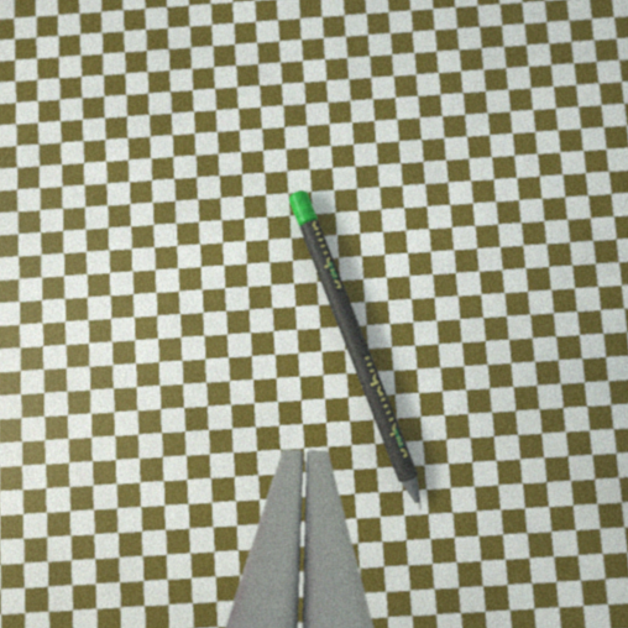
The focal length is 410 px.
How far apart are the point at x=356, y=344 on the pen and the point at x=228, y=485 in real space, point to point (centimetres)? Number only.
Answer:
8.4
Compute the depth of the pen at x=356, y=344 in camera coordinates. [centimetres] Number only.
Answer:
17.6
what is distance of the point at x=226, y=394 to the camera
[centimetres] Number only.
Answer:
18.5
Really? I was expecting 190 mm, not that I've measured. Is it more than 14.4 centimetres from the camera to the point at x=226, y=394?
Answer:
yes
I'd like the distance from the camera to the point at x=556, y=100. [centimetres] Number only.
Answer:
18.8
